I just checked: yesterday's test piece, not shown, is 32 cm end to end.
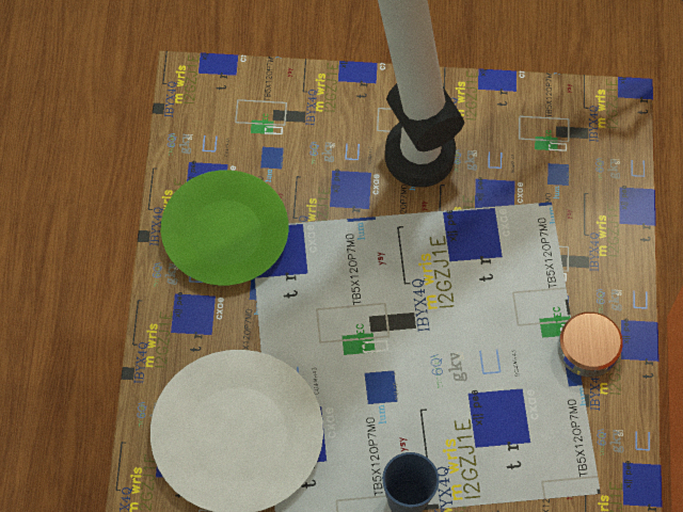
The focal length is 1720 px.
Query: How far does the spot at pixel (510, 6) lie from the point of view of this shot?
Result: 365 cm, roughly.
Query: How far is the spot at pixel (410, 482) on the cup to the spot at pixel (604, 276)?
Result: Close to 41 cm.
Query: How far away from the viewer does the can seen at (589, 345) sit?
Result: About 231 cm from the camera.
